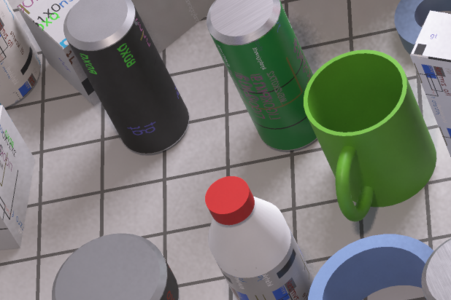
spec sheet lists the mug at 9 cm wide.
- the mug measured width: 9 cm
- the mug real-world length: 14 cm
